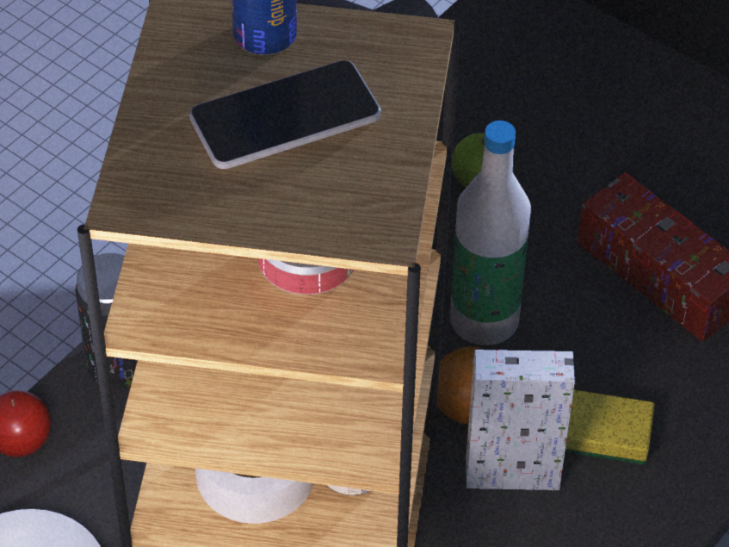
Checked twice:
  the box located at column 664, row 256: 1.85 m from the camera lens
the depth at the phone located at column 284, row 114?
approximately 1.36 m

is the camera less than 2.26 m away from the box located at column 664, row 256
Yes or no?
yes

